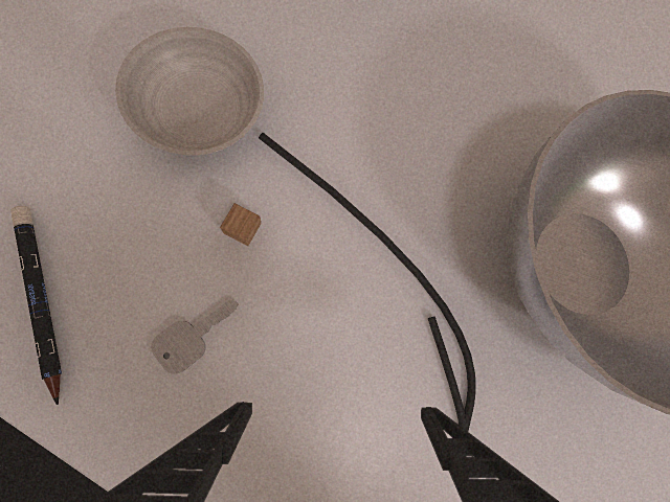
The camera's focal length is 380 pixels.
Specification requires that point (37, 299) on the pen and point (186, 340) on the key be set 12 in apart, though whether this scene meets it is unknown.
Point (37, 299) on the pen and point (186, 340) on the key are 3.6 in apart.
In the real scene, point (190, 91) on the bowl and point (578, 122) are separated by 10.4 in, point to point.
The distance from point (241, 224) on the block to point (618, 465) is 12.2 in.
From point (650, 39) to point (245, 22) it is 14.4 in.
